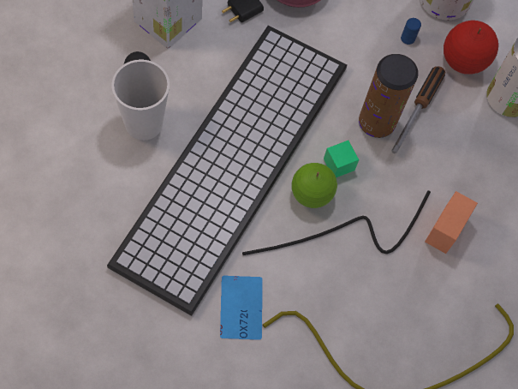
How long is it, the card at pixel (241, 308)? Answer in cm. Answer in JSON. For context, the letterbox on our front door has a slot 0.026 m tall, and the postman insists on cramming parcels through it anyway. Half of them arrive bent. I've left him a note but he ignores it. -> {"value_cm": 8.4}
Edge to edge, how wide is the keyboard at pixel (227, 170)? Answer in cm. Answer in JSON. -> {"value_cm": 12.8}
